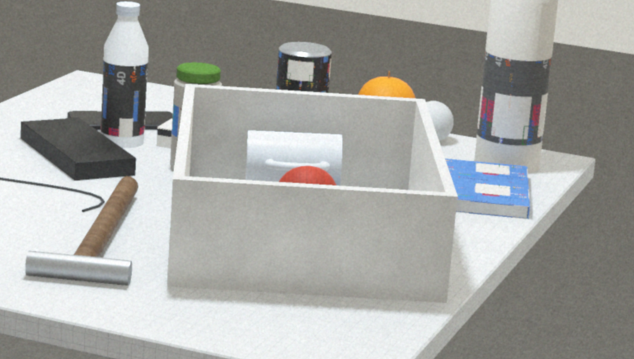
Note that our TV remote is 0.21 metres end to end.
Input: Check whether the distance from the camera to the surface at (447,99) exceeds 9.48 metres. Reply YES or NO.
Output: NO
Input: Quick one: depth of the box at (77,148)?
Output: 2.4 metres
